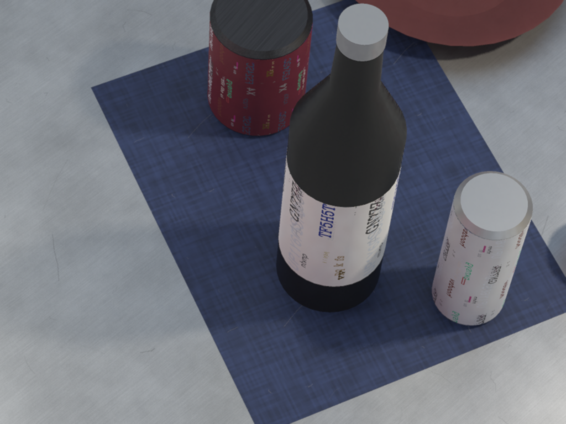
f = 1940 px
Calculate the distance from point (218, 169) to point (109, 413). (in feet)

Approx. 0.7 feet

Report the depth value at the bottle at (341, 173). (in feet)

Approx. 4 feet

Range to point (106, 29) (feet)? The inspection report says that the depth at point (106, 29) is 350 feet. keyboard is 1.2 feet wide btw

Roughly 4.9 feet. The 350 feet figure must have the wrong number or unit.

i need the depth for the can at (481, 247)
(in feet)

Approx. 4.2 feet

